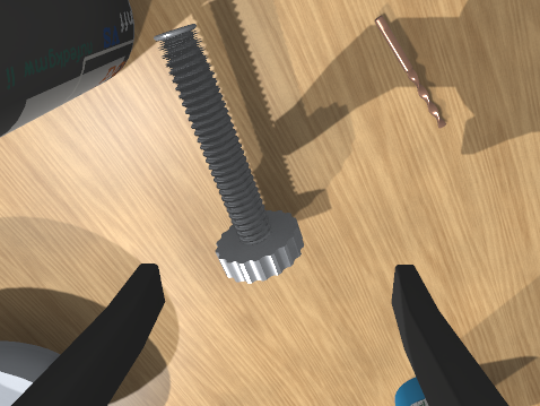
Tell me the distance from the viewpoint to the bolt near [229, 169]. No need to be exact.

Estimated at 16 centimeters.

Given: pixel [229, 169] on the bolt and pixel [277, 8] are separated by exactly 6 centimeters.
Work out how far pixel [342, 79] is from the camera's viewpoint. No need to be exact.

That's 15 centimeters.

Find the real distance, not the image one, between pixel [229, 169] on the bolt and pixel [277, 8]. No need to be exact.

It's 6 centimeters.

